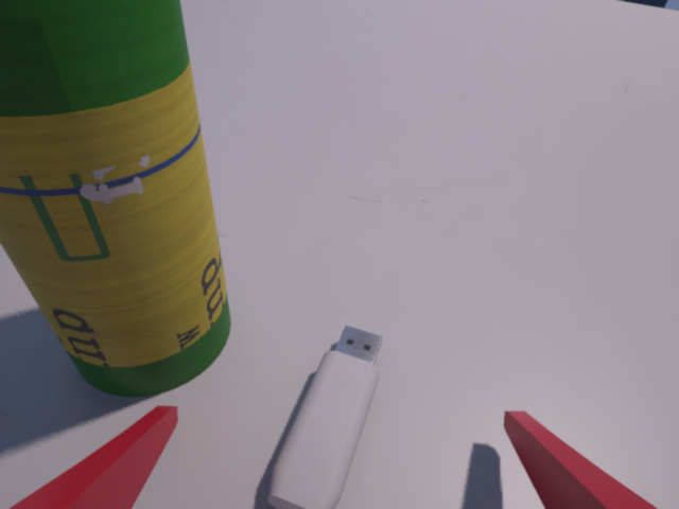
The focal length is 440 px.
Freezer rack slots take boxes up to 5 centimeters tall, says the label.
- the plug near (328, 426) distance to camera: 11 centimeters
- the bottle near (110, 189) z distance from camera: 8 centimeters
